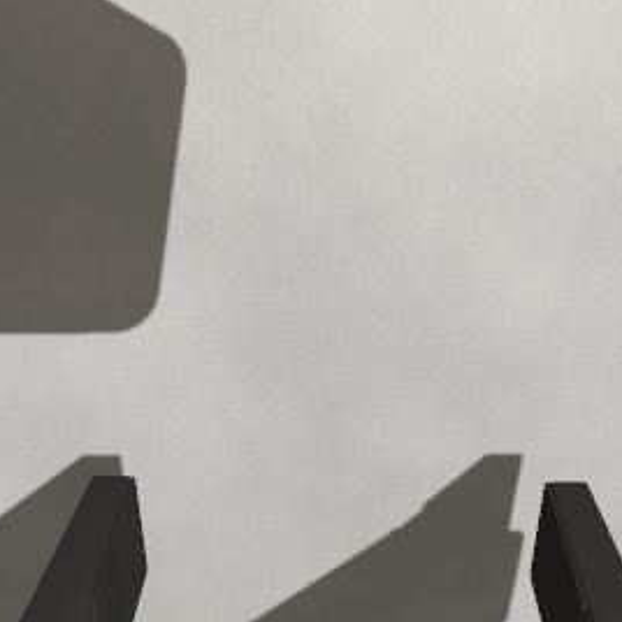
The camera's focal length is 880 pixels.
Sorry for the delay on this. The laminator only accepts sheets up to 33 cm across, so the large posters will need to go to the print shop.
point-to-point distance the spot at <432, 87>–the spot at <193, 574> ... 9 cm
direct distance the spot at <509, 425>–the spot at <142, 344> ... 6 cm
